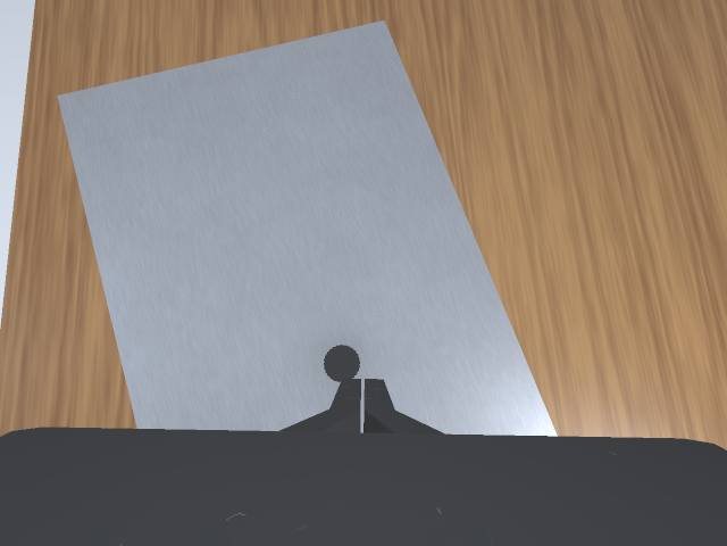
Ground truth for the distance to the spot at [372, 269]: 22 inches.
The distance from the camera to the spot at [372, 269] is 22 inches.
